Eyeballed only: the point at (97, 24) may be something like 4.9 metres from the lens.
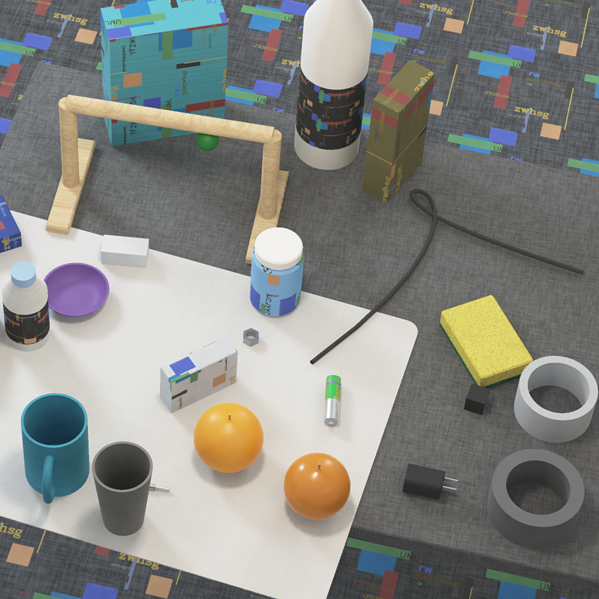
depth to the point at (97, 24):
3.78 metres.
